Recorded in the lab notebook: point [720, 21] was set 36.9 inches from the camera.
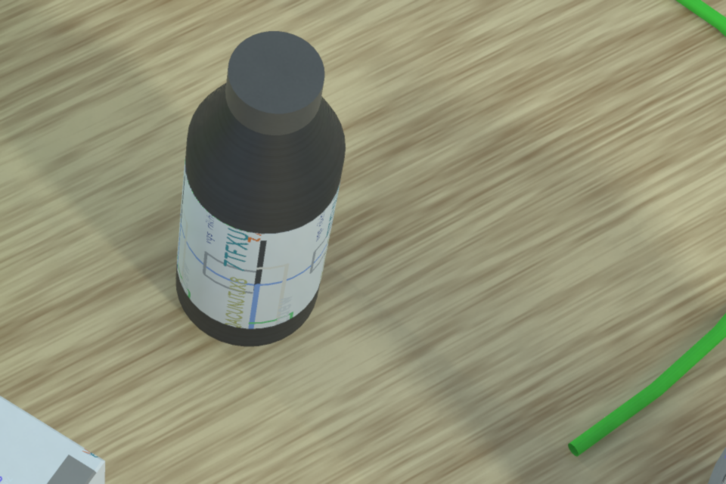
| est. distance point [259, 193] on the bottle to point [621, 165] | 7.6 inches |
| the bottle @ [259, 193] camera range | 30.1 inches |
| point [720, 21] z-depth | 36.9 inches |
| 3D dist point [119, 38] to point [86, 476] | 8.7 inches |
